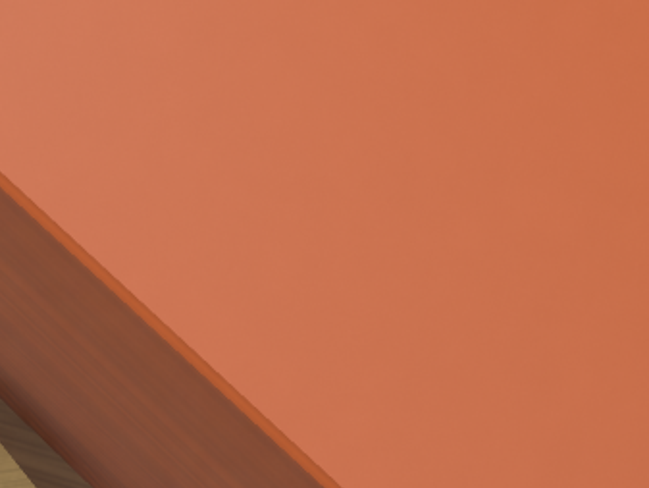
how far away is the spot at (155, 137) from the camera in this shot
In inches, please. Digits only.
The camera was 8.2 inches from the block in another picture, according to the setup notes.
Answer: 6.5
